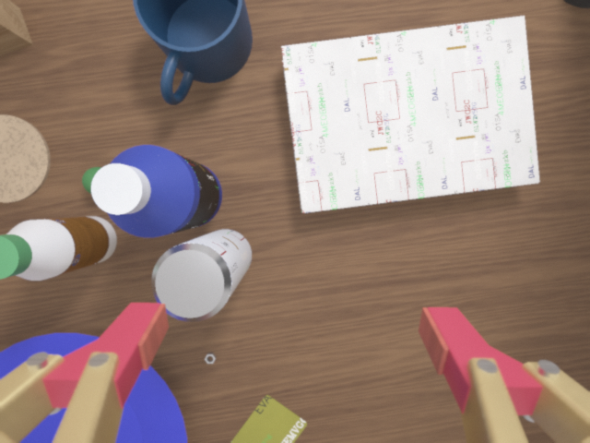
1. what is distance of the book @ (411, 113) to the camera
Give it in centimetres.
33
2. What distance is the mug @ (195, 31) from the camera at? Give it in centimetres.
35.3
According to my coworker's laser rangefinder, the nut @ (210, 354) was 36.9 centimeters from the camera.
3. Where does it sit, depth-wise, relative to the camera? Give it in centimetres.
36.9
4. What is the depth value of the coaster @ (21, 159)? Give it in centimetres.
35.8
